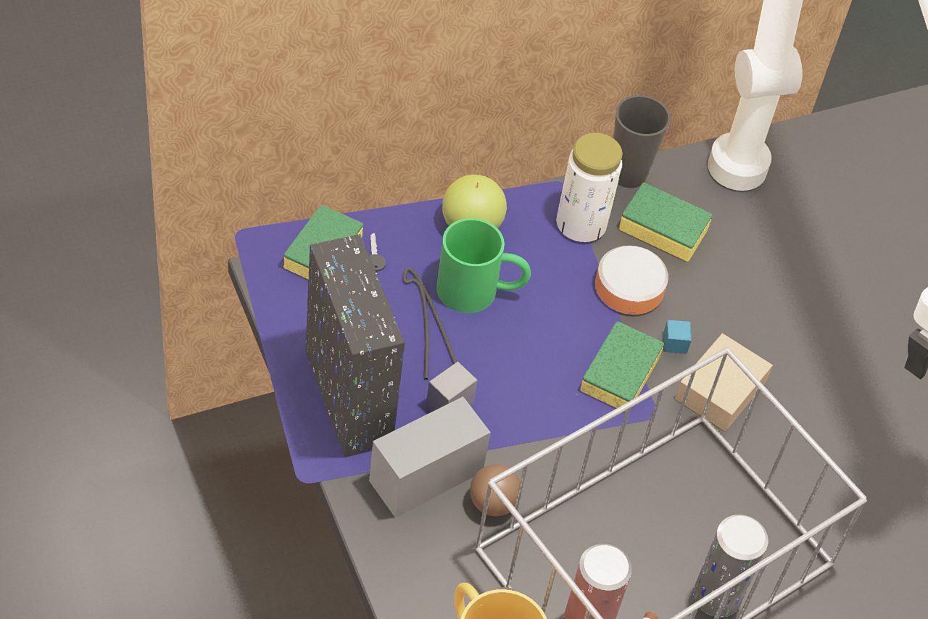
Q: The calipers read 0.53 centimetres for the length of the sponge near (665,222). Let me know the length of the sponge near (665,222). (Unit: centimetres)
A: 0.53 centimetres can't be right. It looks like about 10 centimetres.
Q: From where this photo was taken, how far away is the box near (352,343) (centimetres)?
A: 187 centimetres
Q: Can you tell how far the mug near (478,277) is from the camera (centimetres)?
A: 210 centimetres
